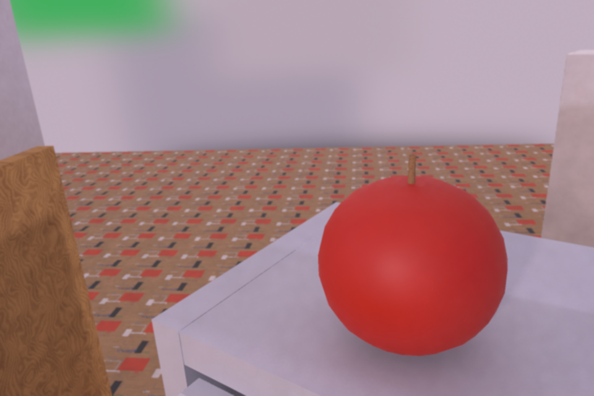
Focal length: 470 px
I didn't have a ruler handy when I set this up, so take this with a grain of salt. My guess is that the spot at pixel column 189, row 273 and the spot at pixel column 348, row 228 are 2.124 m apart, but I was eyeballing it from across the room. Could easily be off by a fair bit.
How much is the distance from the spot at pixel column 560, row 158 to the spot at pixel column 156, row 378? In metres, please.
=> 1.518
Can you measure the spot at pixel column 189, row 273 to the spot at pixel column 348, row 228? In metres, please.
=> 2.356
